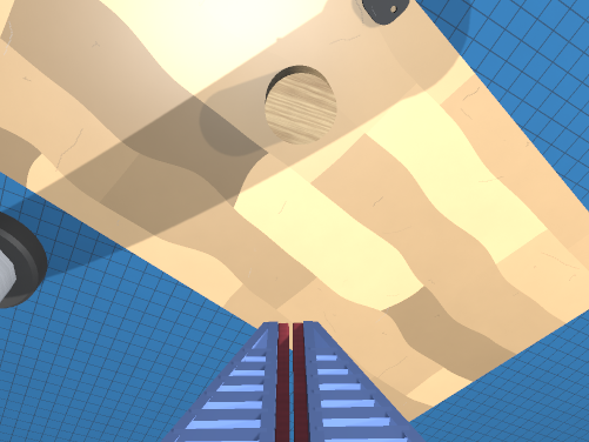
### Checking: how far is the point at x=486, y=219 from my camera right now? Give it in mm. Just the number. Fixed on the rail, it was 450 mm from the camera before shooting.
450

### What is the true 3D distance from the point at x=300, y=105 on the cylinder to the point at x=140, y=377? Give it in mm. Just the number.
408

